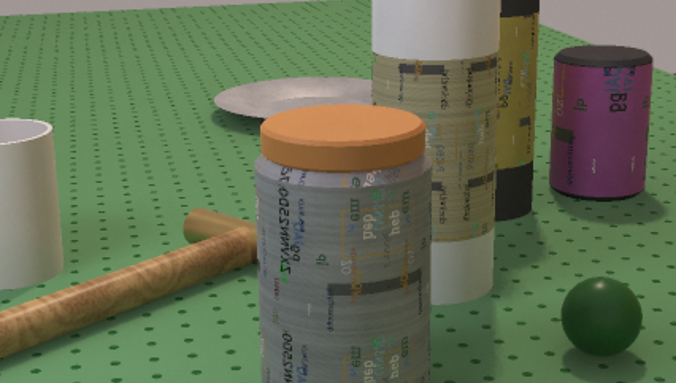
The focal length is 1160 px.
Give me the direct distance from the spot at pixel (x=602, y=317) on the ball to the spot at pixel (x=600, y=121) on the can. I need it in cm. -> Taking depth into account, the spot at pixel (x=602, y=317) on the ball and the spot at pixel (x=600, y=121) on the can are 29.7 cm apart.
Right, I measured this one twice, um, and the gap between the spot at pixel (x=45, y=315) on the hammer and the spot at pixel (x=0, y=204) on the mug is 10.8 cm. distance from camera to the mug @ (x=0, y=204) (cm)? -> The distance from the camera to the mug @ (x=0, y=204) is 72 cm.
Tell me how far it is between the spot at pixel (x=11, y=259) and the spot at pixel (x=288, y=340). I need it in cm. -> A string stretched from the spot at pixel (x=11, y=259) to the spot at pixel (x=288, y=340) would measure 25.9 cm.
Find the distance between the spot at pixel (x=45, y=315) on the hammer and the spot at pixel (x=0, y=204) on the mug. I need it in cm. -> The direct distance between the spot at pixel (x=45, y=315) on the hammer and the spot at pixel (x=0, y=204) on the mug works out to 10.8 cm.
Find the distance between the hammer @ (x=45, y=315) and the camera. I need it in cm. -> The depth of the hammer @ (x=45, y=315) is 64.5 cm.
